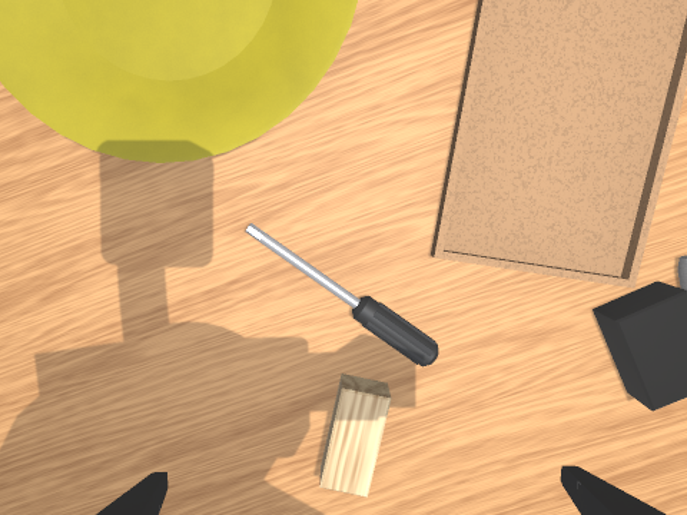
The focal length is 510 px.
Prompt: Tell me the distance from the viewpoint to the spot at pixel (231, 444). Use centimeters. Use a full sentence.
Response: In camera coordinates, the spot at pixel (231, 444) has a depth of 32 cm.

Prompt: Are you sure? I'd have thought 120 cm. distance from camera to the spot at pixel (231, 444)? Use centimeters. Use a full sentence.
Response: In camera coordinates, the spot at pixel (231, 444) has a depth of 32 cm.

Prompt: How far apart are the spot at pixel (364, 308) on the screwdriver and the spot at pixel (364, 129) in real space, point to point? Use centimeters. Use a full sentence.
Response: Measured in 3D, the distance from the spot at pixel (364, 308) on the screwdriver to the spot at pixel (364, 129) is 10.1 cm.

